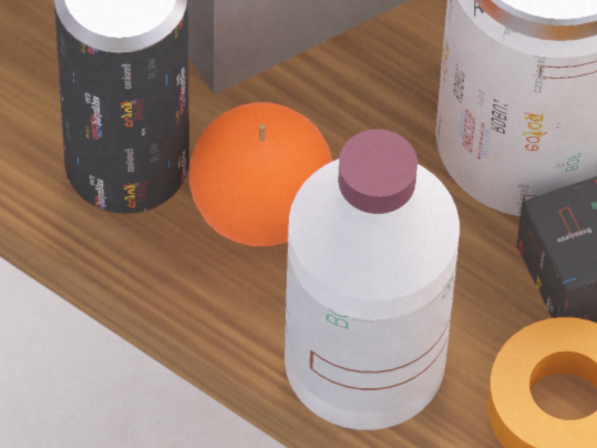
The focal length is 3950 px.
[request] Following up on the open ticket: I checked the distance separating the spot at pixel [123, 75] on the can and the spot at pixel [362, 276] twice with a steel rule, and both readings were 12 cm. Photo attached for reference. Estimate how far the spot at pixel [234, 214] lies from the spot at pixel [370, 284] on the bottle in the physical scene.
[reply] ~11 cm.
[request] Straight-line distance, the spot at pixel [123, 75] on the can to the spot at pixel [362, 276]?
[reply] 12 cm.
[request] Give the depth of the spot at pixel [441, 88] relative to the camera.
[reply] ~149 cm.
